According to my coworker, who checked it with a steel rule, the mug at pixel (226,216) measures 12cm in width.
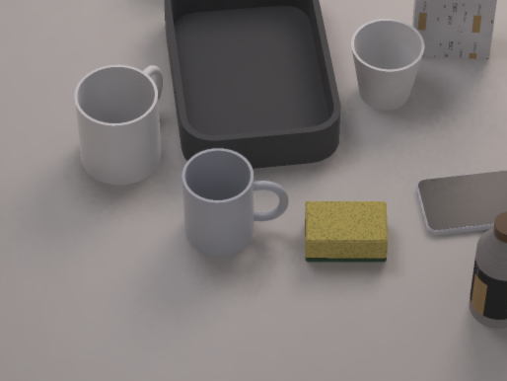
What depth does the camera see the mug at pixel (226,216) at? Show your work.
Actual size ≈ 12.0 cm (given)
Edges: (185, 164), (252, 231)
Size in the image = √((252 - 185)² + (231 - 164)²) = 95 px
Focal length ≈ 1950 px
Distance from the camera = focal length × actual size / size in the image = 1950 × 12.0 / 95 = 246.3 cm
